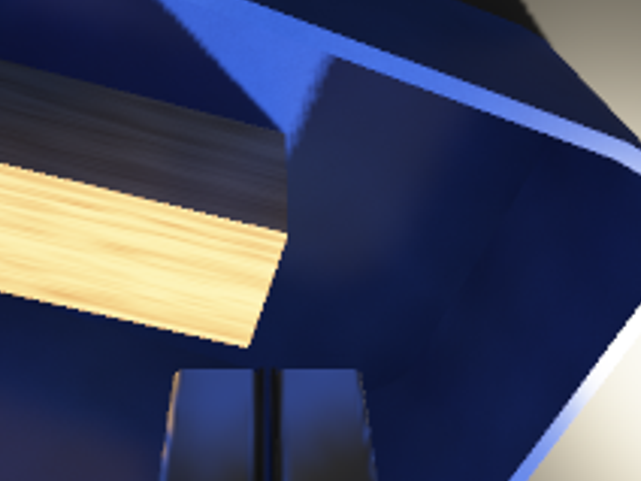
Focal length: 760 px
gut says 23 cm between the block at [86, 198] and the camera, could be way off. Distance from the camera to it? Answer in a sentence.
The z-distance from the camera to the block at [86, 198] is 15 cm.
